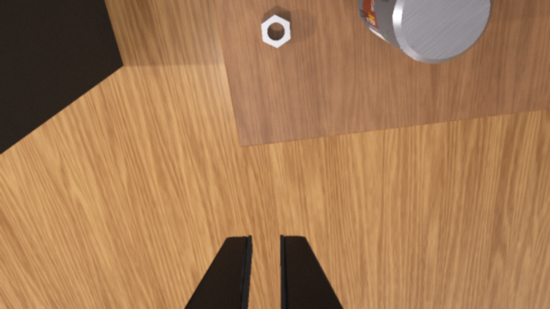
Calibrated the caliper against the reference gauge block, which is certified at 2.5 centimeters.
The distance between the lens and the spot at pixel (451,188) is 118.2 centimeters.
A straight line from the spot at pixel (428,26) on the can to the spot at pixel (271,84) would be 17.6 centimeters long.
